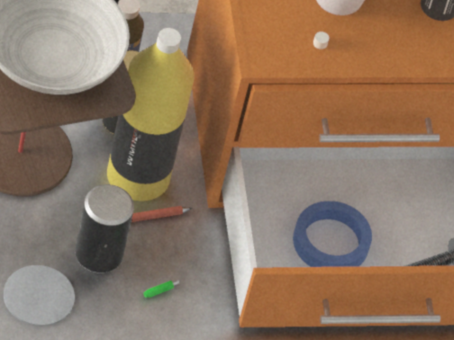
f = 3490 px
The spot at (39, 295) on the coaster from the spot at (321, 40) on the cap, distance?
0.51 m
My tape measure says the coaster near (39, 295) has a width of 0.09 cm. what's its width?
0.09 cm can't be right. It looks like about 0.09 m.
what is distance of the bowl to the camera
4.62 m, roughly.
